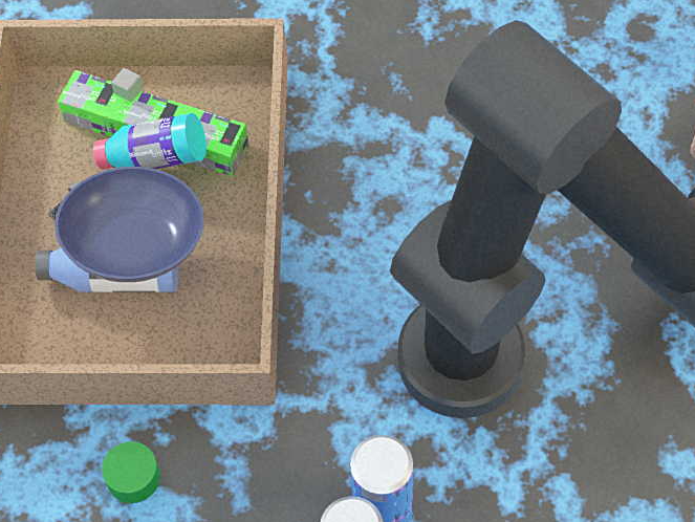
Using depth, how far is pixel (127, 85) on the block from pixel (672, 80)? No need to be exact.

2 feet

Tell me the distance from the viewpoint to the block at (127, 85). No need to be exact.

5 feet

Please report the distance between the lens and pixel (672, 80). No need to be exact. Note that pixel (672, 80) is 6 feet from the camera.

6 feet

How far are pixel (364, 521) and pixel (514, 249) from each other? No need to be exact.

1 foot

